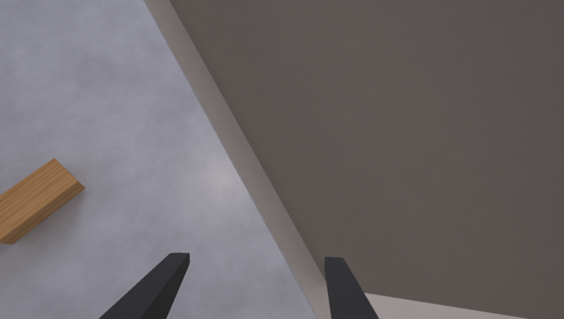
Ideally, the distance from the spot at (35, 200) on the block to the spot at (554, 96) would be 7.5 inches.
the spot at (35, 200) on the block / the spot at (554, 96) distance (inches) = 21.6
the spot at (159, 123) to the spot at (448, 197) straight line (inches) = 18.3
